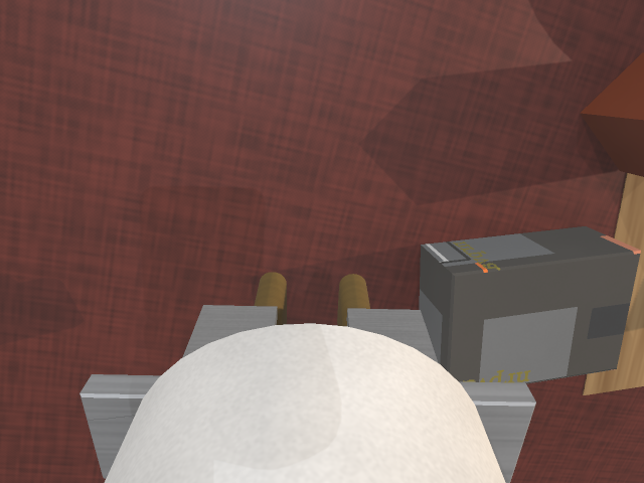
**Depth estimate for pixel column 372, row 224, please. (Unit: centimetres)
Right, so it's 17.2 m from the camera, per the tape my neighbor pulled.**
I think there's been a mix-up: it looks like 17.2 cm, not 17.2 m.

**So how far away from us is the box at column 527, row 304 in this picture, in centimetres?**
16 cm

